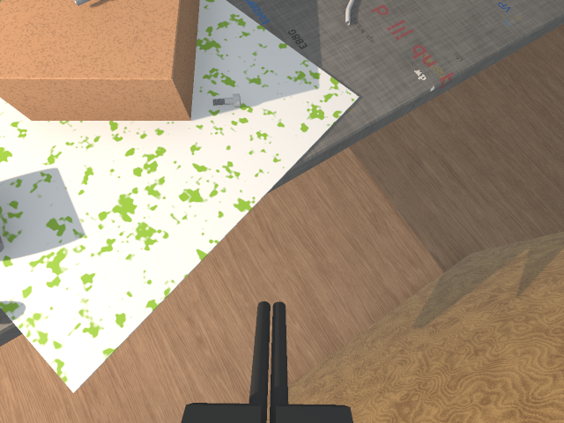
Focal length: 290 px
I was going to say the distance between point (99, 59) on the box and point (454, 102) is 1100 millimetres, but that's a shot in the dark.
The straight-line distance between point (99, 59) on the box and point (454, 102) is 1310 millimetres.
